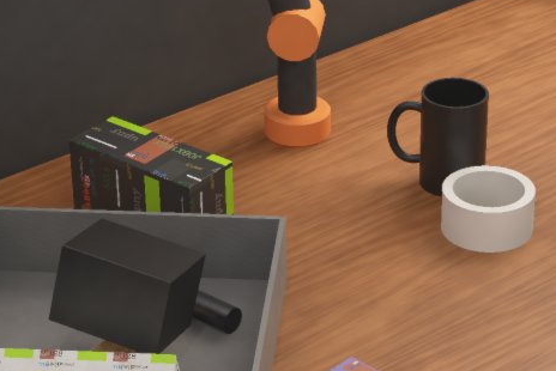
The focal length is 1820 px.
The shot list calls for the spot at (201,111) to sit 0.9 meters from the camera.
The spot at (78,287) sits 1.6 meters from the camera.
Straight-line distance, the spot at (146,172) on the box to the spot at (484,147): 0.4 meters.
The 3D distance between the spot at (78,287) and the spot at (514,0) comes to 1 meter.
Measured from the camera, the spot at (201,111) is 2.2 meters away.
